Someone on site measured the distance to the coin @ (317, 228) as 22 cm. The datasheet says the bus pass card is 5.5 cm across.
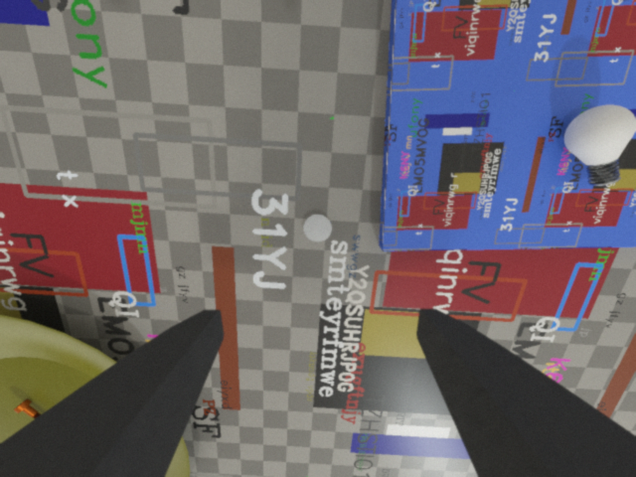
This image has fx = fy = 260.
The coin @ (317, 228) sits 22 cm from the camera.
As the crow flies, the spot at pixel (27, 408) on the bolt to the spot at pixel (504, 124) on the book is 51 cm.
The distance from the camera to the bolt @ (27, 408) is 27.4 cm.
